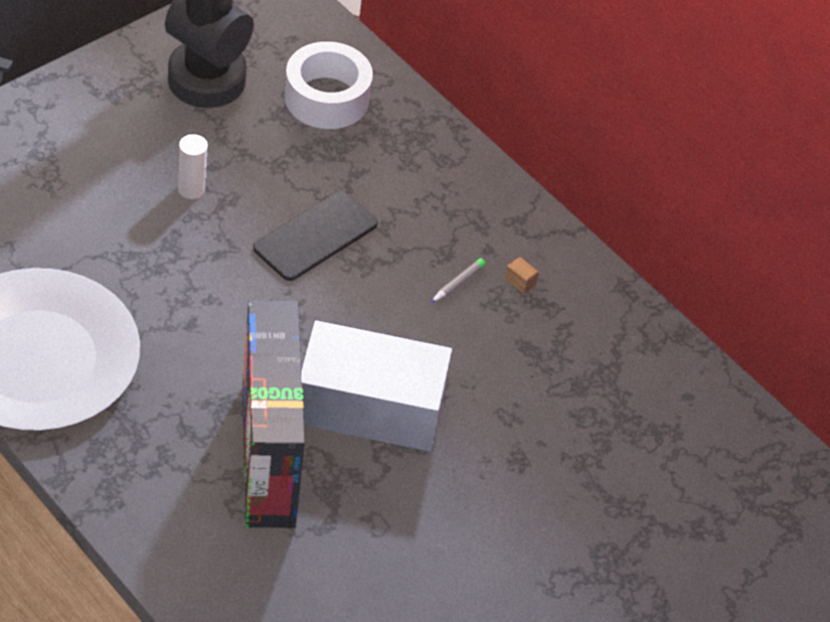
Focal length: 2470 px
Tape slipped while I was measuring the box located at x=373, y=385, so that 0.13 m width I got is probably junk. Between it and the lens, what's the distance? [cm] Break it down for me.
True size ≈ 16.1 cm
Edges: (301, 371), (441, 400)
Size in the image = √((441 - 301)² + (400 - 371)²) = 143 px
Depth = focal length × true size / size in the image = 2470 × 16.1 / 143 = 278.1 cm
